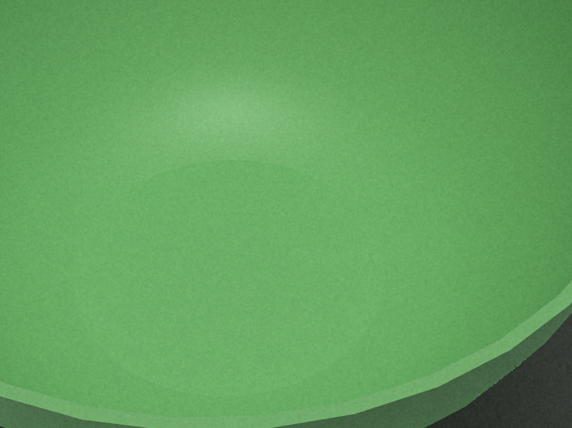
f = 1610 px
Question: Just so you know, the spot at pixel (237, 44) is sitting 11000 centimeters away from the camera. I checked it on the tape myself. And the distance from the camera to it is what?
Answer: I think there's been a mix-up: it looks like 44 centimeters, not 11000 centimeters.

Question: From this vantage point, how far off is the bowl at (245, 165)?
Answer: 43 centimeters

